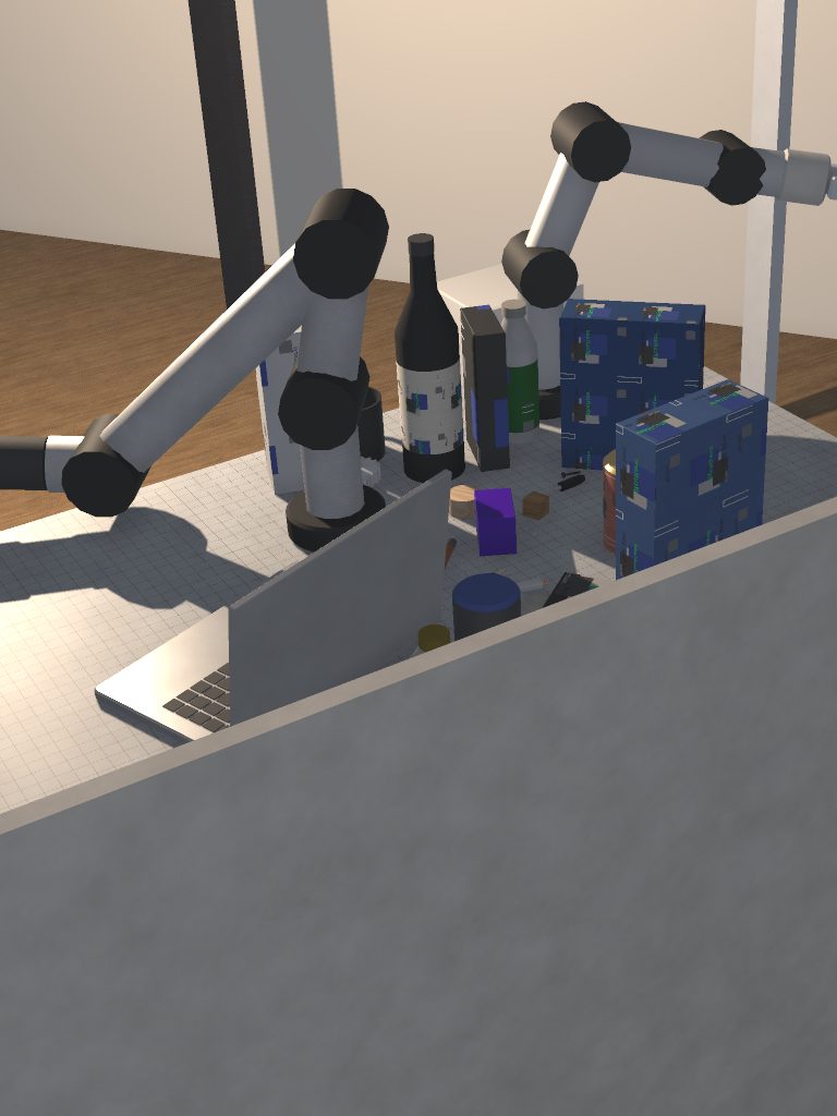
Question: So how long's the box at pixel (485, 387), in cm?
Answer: 20cm end to end.

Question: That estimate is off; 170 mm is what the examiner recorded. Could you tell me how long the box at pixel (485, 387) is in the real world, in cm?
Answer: The answer is 17cm.

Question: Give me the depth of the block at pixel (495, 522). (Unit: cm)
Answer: The camera is 162cm from the block at pixel (495, 522).

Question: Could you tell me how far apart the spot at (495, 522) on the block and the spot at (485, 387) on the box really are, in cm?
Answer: It comes to 18cm.

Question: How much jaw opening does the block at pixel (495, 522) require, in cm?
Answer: 4cm wide.

